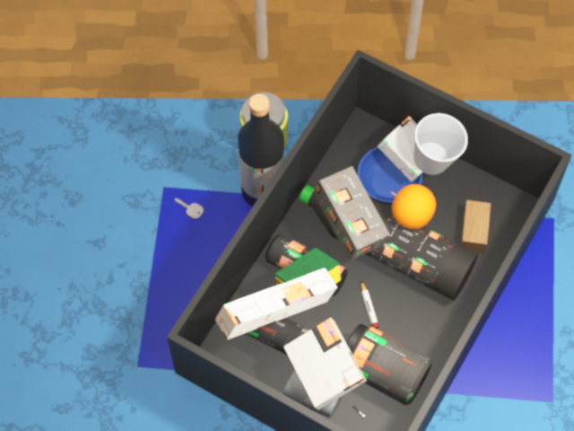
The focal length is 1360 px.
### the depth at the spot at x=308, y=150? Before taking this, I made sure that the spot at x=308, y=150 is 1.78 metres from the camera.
1.78 metres

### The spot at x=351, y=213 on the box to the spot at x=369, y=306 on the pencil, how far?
approximately 0.14 metres

